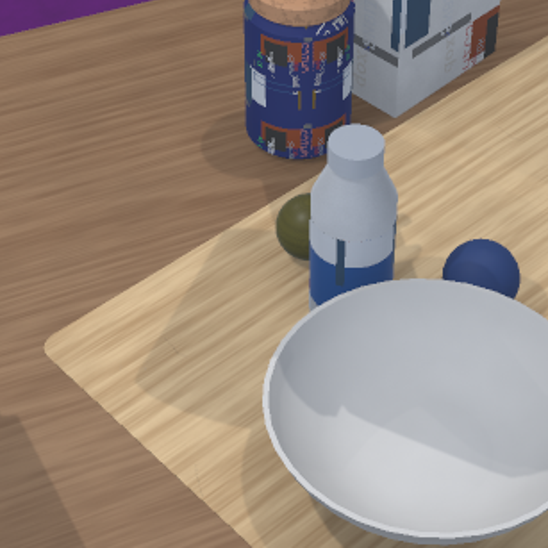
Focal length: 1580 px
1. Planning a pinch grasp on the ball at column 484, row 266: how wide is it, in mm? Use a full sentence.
In reality, the ball at column 484, row 266 is 39 millimeters wide.
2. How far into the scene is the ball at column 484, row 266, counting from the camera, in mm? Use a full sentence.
The distance from the camera to the ball at column 484, row 266 is 878 millimeters.
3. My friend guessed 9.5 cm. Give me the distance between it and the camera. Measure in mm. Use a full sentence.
Along the camera's viewing axis, the ball at column 484, row 266 is 878 millimeters out.
